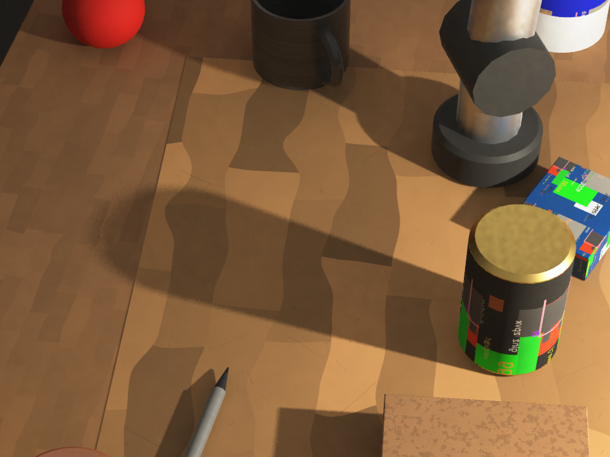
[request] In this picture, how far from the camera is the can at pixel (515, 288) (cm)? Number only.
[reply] 103.3
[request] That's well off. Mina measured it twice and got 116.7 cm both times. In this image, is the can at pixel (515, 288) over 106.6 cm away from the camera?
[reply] yes
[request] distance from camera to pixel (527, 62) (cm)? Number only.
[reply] 130.1
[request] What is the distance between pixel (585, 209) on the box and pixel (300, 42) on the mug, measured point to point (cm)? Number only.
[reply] 31.6
